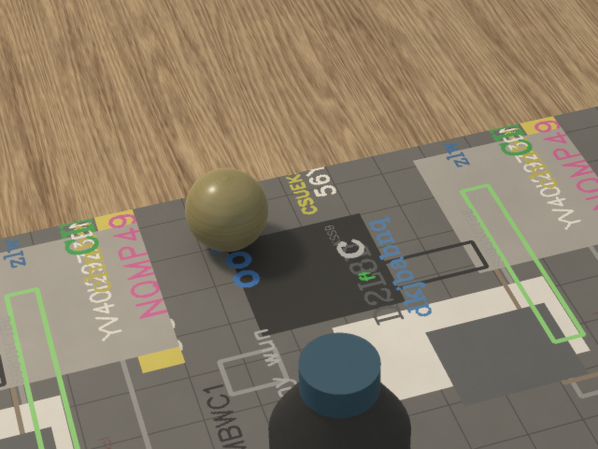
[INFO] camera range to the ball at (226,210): 69.9 cm
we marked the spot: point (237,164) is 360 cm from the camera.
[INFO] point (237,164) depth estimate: 360 cm
